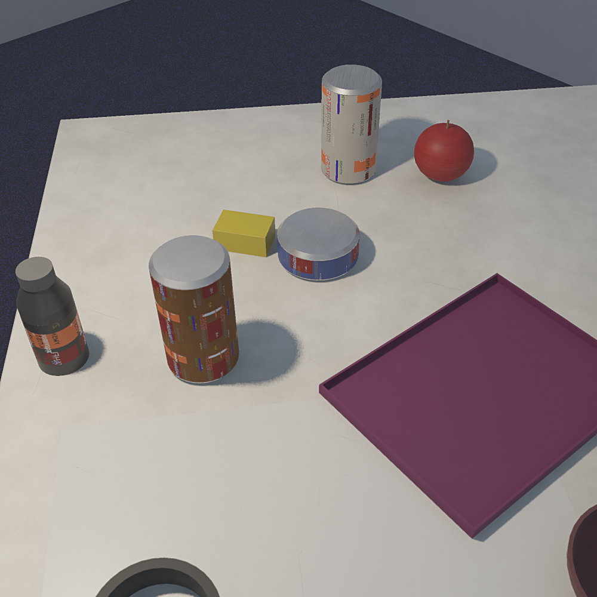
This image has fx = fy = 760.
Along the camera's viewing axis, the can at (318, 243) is 30 inches out.
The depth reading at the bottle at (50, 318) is 25 inches.
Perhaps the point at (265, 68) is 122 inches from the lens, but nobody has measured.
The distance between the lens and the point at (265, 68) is 120 inches.
